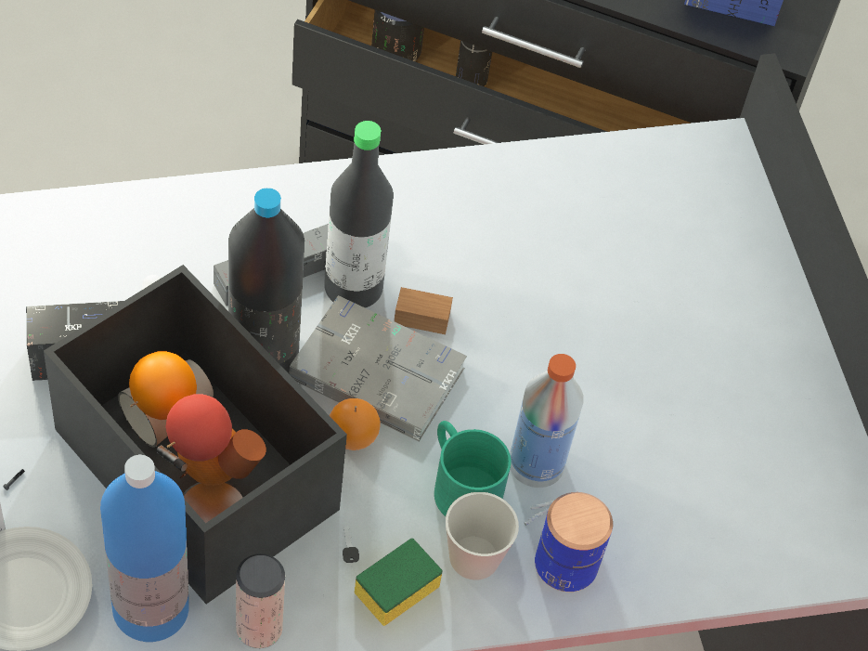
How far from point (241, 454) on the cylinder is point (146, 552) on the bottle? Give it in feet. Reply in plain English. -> Just about 0.7 feet.
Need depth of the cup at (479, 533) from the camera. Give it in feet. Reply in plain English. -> The cup at (479, 533) sits about 7.1 feet away.
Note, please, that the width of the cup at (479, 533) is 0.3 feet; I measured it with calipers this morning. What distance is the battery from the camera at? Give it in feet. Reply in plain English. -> The depth is 7.7 feet.
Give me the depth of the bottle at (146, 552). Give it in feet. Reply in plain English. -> 6.9 feet from the camera.
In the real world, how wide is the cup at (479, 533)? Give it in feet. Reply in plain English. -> 0.3 feet
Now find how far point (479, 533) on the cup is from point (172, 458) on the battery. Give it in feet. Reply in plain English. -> It comes to 1.3 feet.
